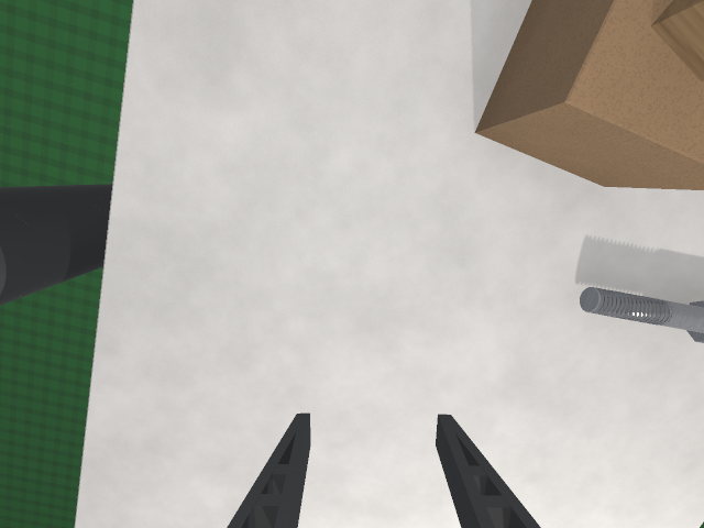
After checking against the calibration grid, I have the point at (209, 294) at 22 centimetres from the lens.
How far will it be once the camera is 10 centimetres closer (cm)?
12 centimetres
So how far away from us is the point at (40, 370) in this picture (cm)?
90.8 centimetres
